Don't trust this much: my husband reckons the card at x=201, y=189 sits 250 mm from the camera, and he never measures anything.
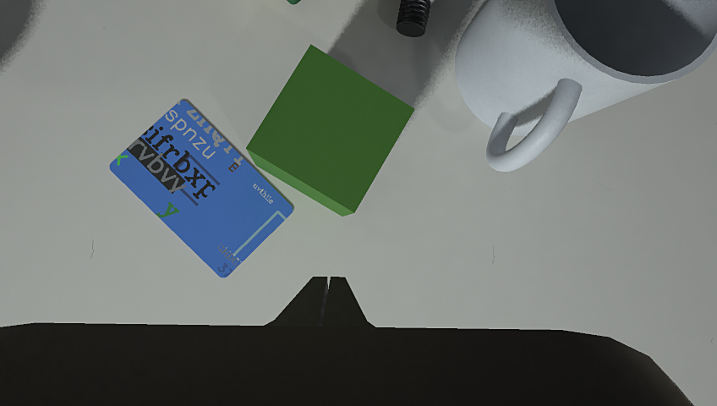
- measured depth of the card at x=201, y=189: 256 mm
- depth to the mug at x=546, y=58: 196 mm
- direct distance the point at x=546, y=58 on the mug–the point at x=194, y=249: 195 mm
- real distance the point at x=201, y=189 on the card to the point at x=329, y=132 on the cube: 88 mm
